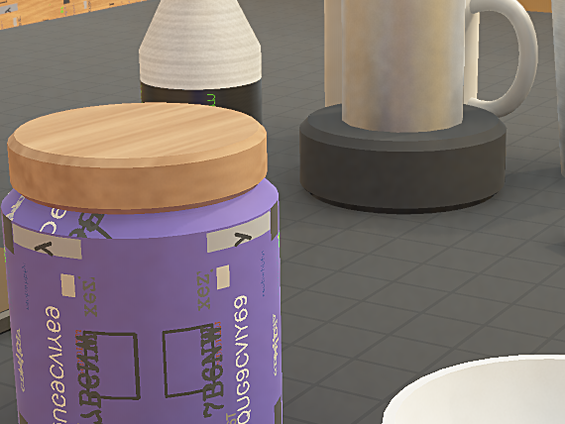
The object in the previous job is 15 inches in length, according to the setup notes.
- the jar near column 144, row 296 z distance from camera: 14.1 inches
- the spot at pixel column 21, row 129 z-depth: 15.2 inches
